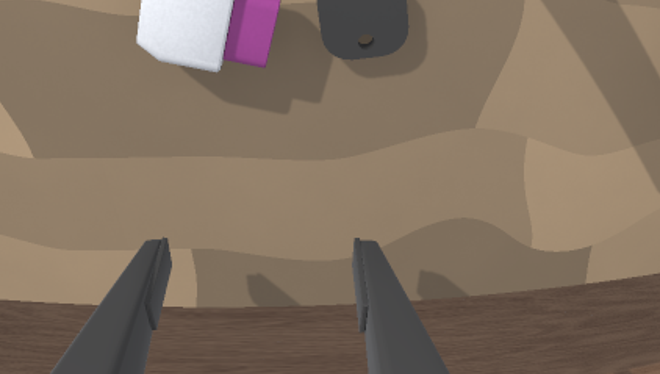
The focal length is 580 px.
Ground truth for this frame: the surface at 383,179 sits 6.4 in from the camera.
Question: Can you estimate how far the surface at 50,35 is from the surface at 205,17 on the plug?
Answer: It comes to 1.8 in.

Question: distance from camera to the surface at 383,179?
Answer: That's given as 6.4 in.

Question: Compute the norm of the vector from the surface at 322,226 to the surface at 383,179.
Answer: 0.9 in

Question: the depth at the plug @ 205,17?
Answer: 4.8 in.

